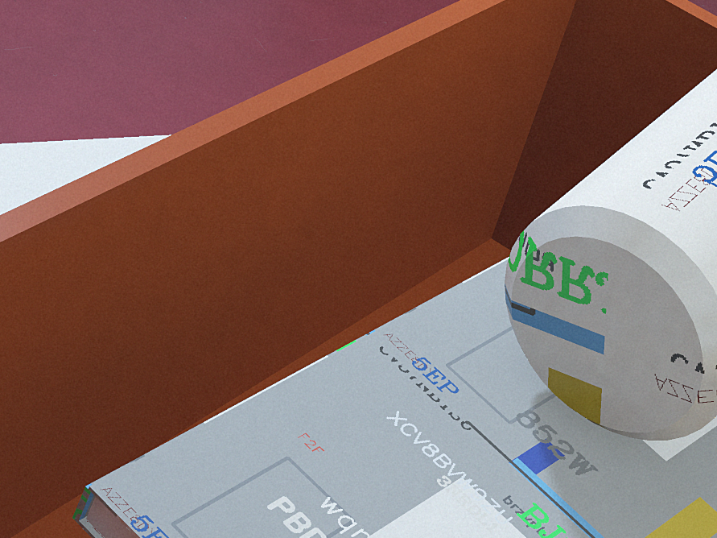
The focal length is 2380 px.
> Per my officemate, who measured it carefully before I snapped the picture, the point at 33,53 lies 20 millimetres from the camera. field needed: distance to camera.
Roughly 2397 millimetres. The 20 millimetres figure must have the wrong number or unit.
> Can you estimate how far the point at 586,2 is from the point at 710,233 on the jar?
214 millimetres.
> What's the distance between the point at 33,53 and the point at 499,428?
1815 millimetres.
